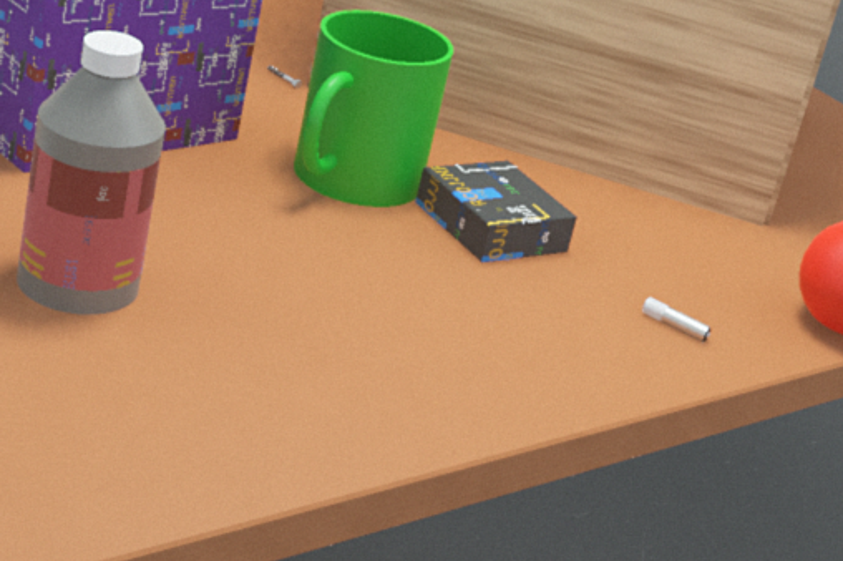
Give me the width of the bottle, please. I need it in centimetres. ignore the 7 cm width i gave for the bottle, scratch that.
For the bottle, the width is 6.5 cm.
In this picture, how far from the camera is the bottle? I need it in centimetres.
The range from the camera to the bottle is 96.9 cm.
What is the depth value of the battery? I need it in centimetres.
Along the camera's viewing axis, the battery is 114 cm out.
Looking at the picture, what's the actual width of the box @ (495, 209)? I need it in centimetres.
The width across the box @ (495, 209) works out to 9.2 cm.
